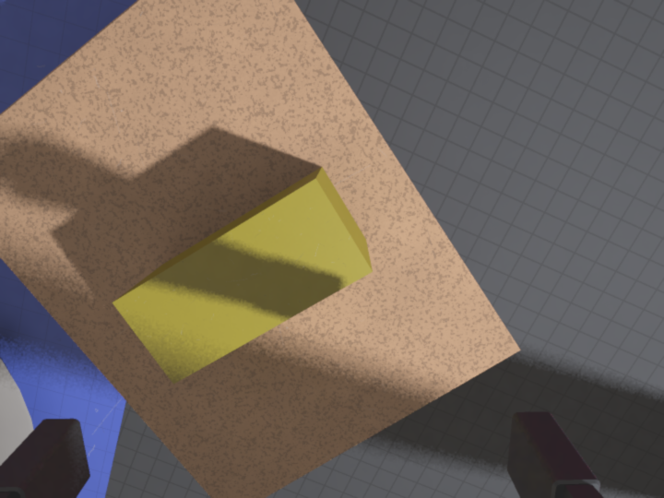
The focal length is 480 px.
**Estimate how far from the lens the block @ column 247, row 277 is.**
About 15.7 cm

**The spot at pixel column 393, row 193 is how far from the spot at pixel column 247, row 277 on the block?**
About 7.2 cm

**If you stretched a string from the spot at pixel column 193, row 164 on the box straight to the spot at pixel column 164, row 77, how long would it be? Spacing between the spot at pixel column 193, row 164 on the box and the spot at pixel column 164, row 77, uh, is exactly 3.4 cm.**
3.4 cm

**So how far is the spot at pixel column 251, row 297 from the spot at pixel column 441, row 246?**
About 8.4 cm

